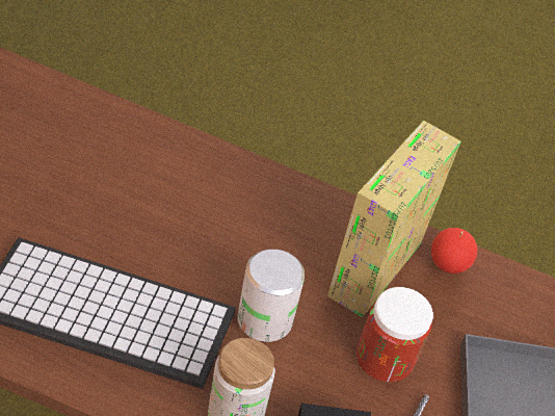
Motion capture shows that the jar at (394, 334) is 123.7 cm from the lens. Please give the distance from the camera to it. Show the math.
Distance from the camera ≈ 123.7 cm (your figure)
So the depth is 123.7 cm.
